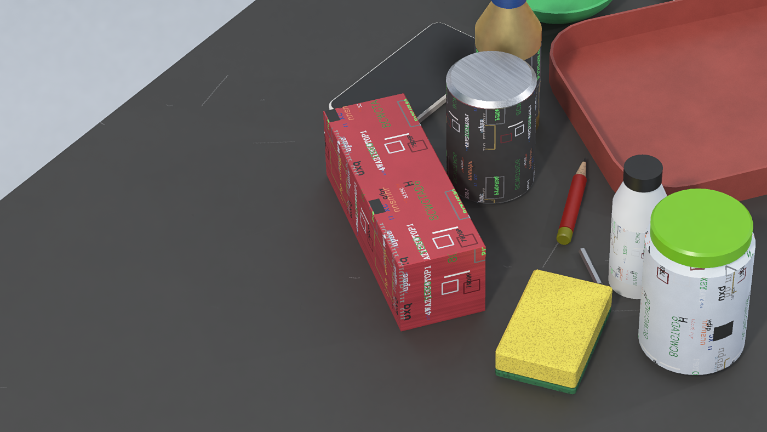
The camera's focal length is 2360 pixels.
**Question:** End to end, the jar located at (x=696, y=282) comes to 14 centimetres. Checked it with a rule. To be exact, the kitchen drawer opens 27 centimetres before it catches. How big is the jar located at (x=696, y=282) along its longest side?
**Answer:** 14 centimetres

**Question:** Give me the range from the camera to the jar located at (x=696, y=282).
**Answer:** 170 centimetres

